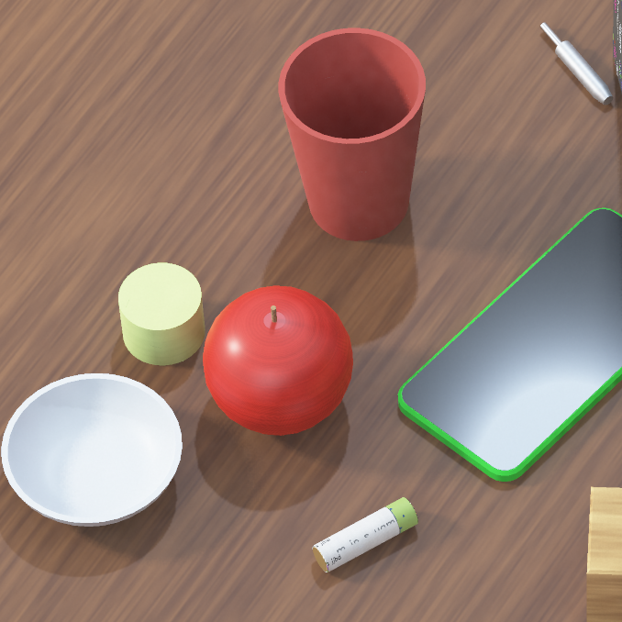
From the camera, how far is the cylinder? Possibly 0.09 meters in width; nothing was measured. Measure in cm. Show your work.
Real size ≈ 3.9 cm
Opposite edges: (121, 319), (202, 309)
Apparent size = √((202 - 121)² + (319 - 309)²) = 82 px
Focal length ≈ 4830 px
Depth = focal length · real size / apparent size = 4830 · 3.9 / 82 = 229.7 cm
